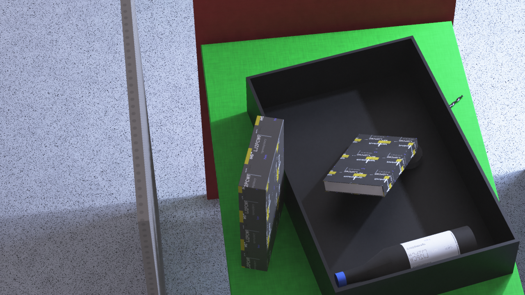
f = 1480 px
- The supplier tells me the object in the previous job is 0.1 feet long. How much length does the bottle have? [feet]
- It's about 1 foot long.
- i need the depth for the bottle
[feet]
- The depth is 10.1 feet.
